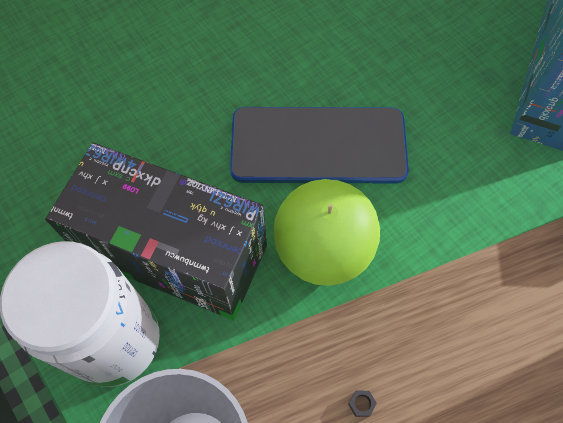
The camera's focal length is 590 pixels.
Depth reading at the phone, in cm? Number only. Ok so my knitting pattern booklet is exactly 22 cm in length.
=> 47.8
